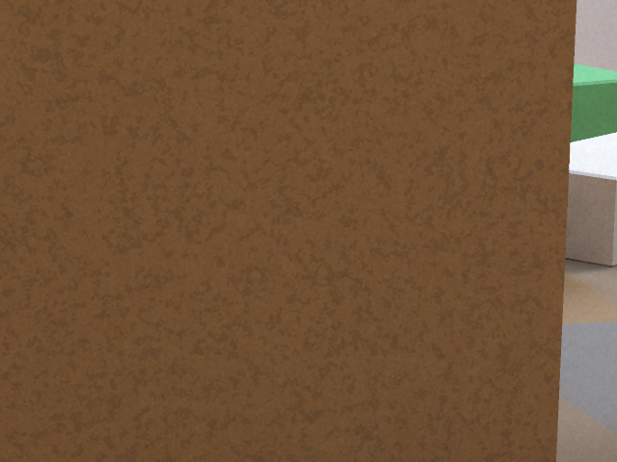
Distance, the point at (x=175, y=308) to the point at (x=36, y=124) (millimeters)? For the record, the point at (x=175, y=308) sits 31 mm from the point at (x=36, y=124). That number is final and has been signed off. Straight line: 31 mm.
